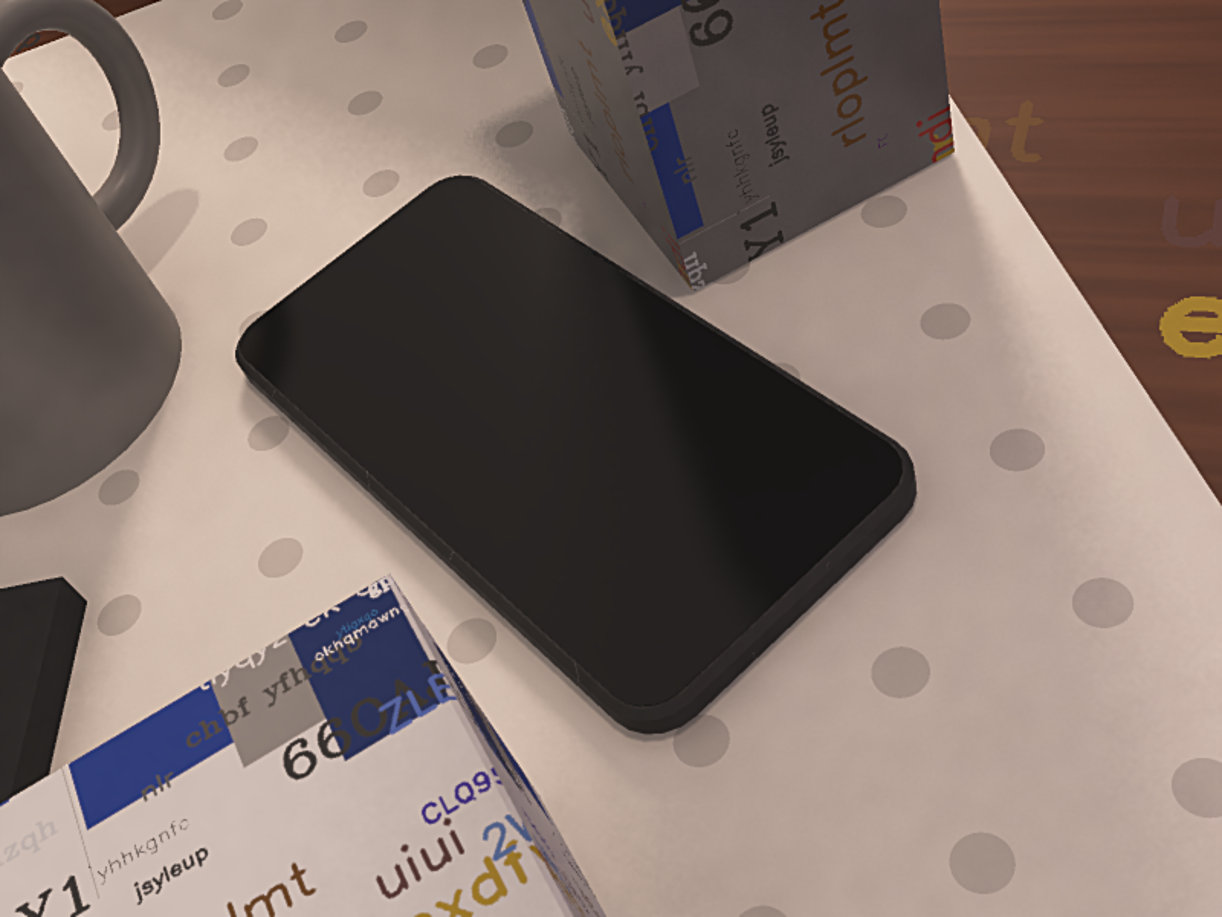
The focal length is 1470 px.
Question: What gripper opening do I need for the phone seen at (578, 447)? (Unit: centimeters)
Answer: About 7.5cm across.

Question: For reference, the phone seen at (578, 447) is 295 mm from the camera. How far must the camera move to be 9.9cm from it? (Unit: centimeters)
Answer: That would be 19.6cm.

